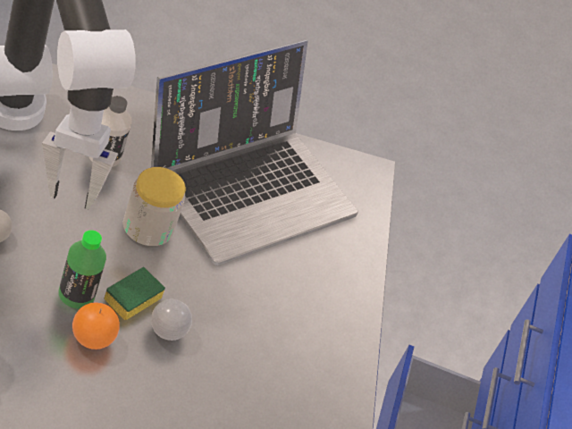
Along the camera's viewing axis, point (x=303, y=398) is 236 cm out.
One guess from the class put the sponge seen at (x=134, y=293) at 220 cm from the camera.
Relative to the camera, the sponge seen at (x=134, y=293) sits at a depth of 237 cm.
